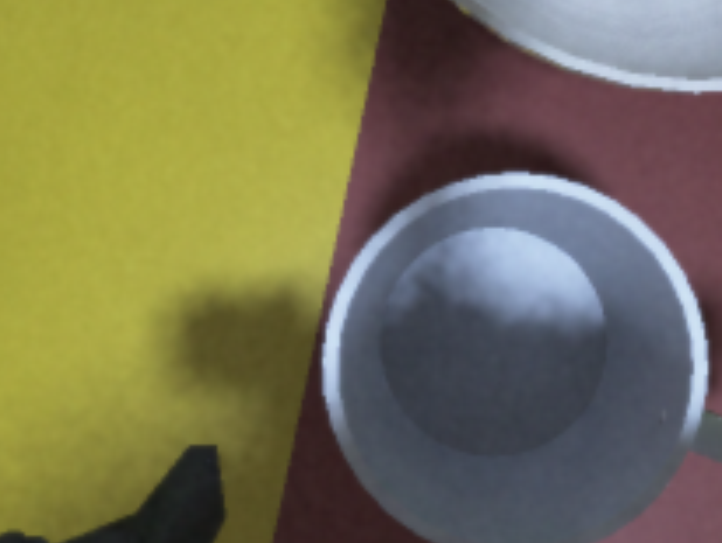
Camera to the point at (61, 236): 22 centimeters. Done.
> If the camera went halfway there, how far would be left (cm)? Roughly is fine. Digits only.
11
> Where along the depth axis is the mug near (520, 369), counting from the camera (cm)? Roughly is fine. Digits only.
20
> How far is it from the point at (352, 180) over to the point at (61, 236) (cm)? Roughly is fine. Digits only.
8
